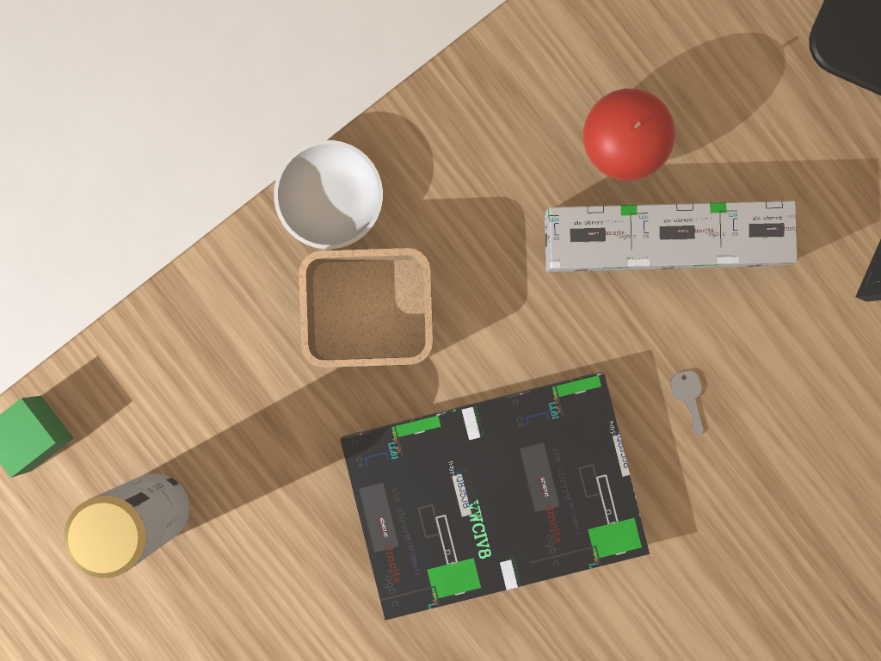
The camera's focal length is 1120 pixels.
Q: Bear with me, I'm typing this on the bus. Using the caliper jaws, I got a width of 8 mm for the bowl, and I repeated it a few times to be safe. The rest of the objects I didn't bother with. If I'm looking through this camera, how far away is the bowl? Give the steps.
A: 8 mm can't be right, so I'll go by the picture.
Real size ≈ 8.0 cm
Opposite edges: (274, 194), (382, 194)
Apparent size = 382 - 274 = 108 px
Distance = focal length · real size / apparent size = 1120 · 8.0 / 108 = 83.0 cm
